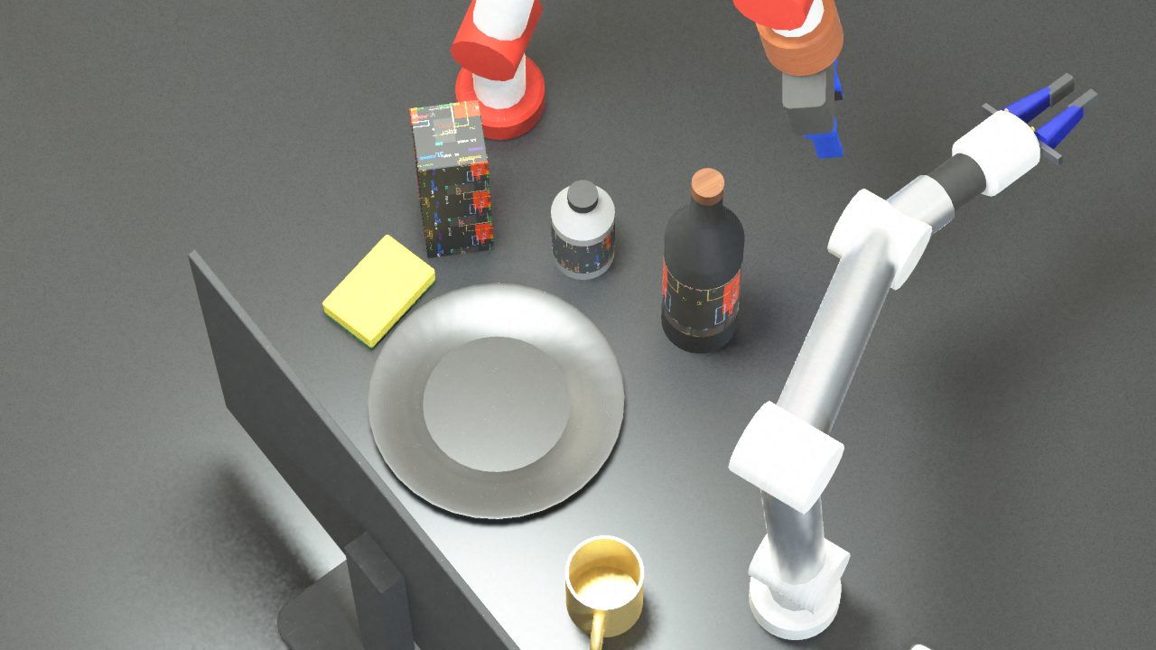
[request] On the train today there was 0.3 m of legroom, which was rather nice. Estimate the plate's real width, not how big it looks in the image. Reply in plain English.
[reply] About 0.25 m.
